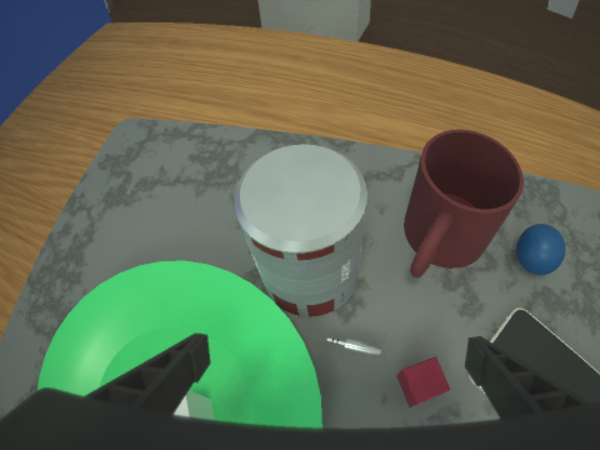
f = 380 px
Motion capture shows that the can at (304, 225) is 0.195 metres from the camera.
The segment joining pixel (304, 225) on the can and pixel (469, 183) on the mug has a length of 0.182 metres.
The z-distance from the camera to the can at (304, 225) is 0.195 metres.
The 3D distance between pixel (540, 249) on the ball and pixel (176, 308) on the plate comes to 0.285 metres.
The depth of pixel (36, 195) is 0.379 metres.
